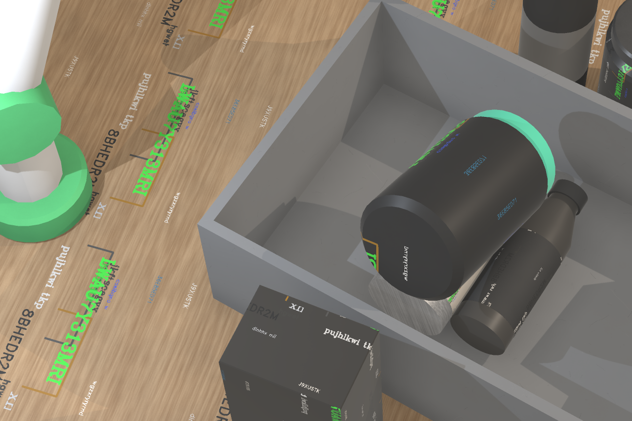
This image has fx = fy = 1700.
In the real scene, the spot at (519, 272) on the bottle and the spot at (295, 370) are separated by 24 cm, point to point.
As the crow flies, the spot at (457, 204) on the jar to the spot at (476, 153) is 5.6 cm.
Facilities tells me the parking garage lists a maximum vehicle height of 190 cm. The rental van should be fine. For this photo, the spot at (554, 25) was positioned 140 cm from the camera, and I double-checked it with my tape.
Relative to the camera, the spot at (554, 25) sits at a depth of 140 cm.
